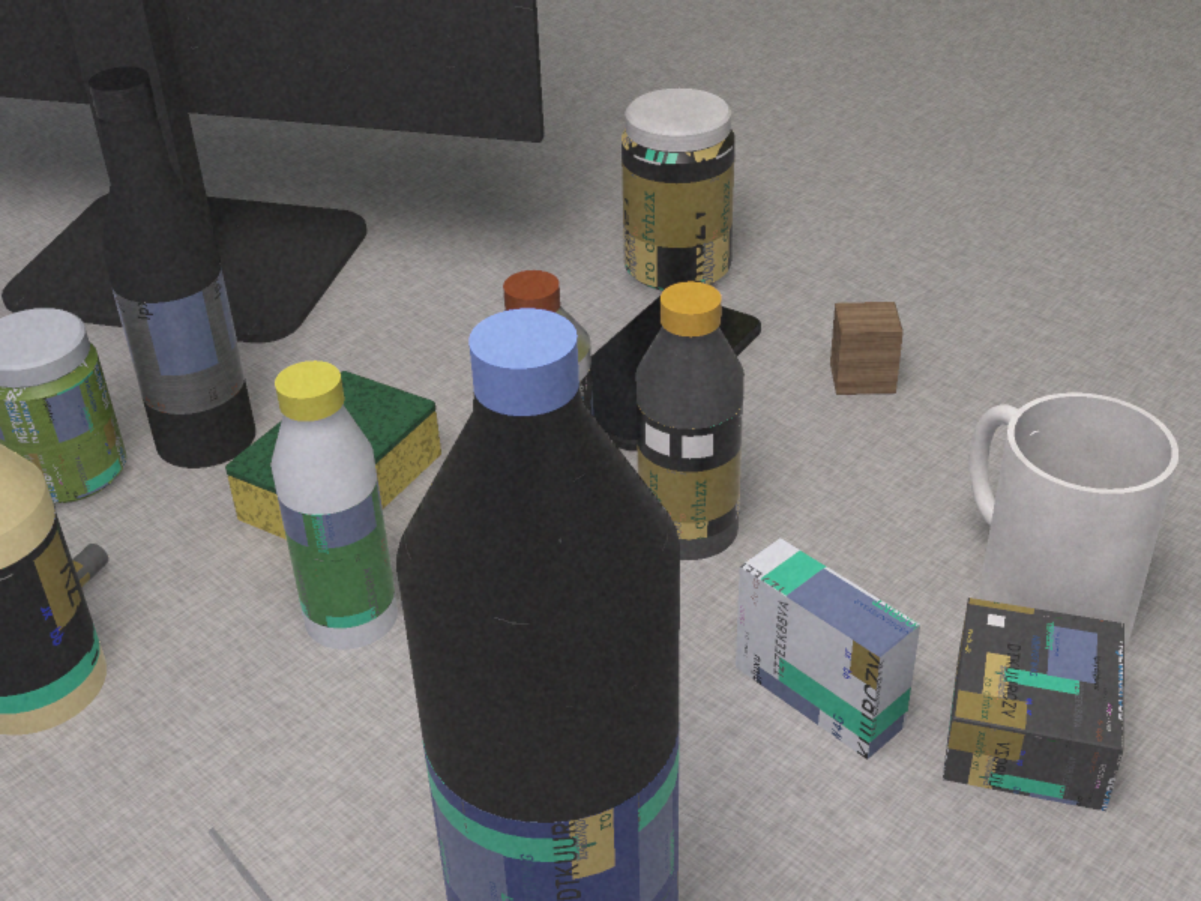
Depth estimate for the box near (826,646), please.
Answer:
About 66.6 centimetres.
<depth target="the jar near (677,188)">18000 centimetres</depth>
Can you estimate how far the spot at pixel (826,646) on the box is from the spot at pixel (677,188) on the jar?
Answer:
About 39 centimetres.
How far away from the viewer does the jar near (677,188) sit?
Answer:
About 95.4 centimetres, going by the photo. Is 18000 centimetres a typo?
